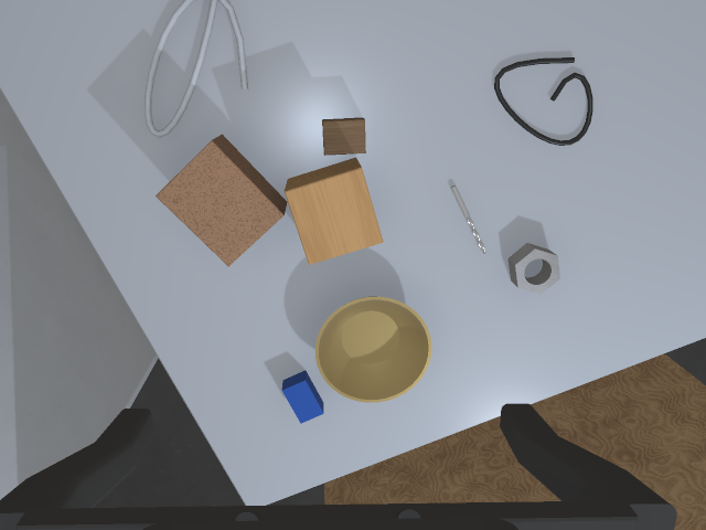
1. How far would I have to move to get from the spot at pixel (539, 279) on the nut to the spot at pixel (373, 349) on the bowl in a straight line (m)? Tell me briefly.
About 0.167 m.
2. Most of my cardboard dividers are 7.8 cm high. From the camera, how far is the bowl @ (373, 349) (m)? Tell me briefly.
Roughly 0.548 m from the viewpoint.
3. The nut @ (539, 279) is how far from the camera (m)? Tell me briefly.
It's 0.529 m away.
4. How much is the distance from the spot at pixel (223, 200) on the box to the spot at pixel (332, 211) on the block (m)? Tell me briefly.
Around 0.086 m.
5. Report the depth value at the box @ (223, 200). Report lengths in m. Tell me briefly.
0.443 m from the camera.
